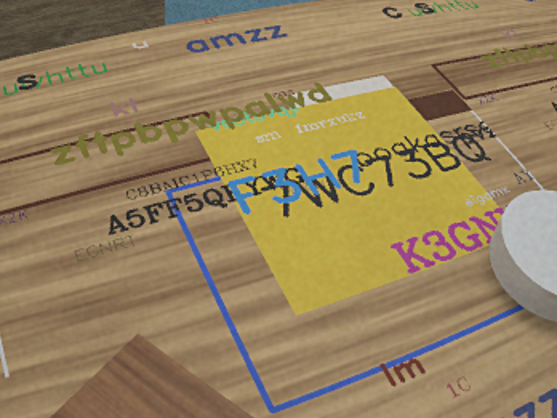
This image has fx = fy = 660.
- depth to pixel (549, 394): 0.172 m
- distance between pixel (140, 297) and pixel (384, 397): 0.073 m
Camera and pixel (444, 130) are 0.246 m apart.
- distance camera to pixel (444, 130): 0.246 m
